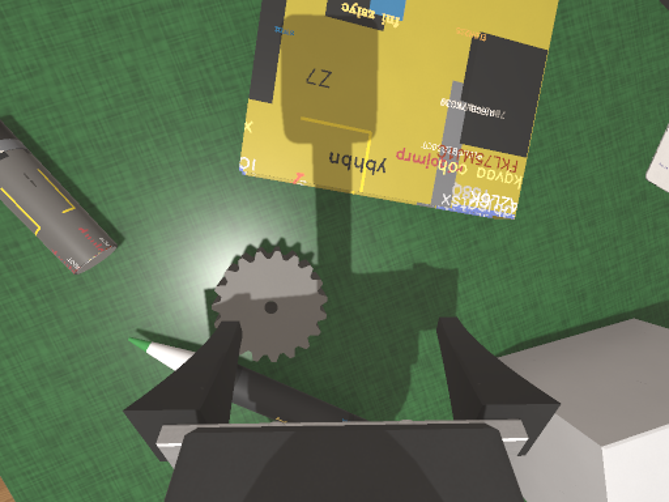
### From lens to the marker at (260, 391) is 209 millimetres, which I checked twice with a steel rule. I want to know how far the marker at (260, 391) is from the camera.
209 millimetres.

